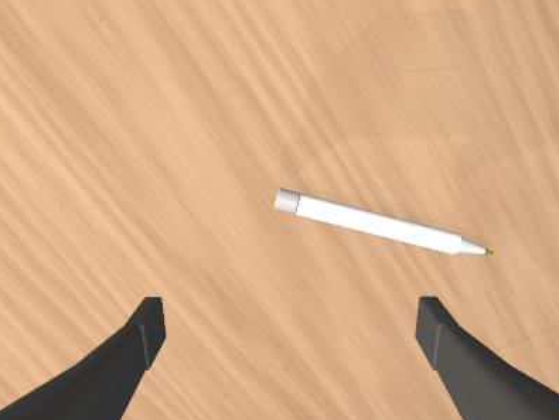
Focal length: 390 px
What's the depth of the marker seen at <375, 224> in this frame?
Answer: 24.4 cm
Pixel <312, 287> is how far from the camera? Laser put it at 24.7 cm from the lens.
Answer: 24.7 cm
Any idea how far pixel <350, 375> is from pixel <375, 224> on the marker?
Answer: 11.1 cm
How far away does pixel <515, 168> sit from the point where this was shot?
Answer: 22.6 cm
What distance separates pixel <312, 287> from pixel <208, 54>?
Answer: 14.9 cm
